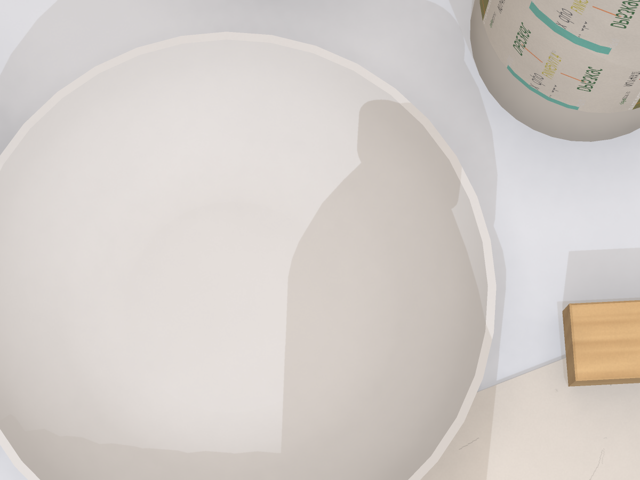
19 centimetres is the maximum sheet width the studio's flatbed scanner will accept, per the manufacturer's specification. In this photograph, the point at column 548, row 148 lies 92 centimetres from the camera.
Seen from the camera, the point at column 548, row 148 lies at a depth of 92 centimetres.
